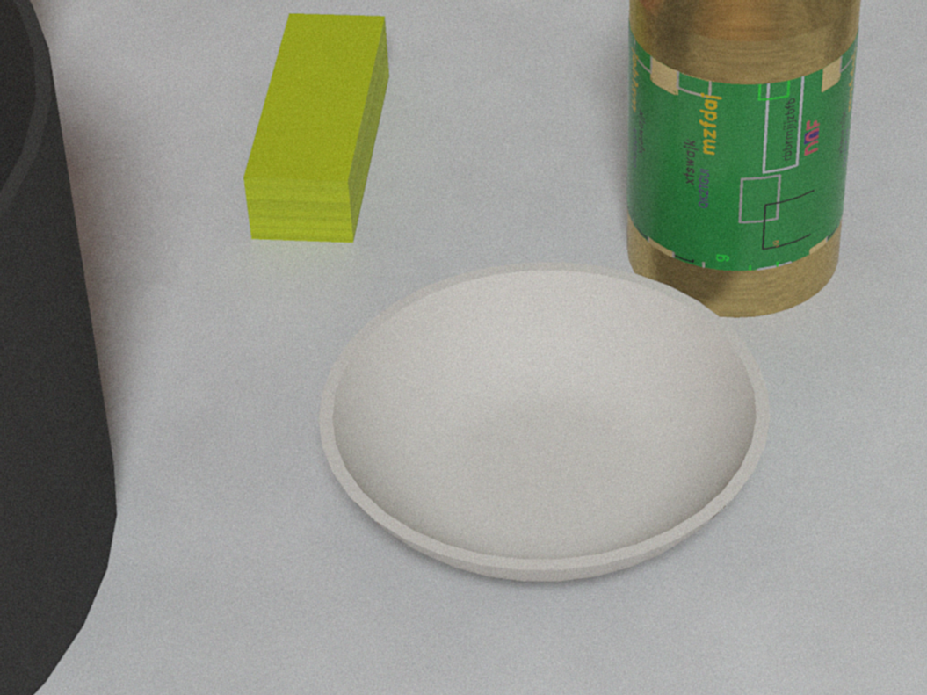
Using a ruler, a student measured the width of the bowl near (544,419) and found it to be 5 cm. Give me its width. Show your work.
True size = 5.0 cm (from the question)
Answer: 5.0 cm
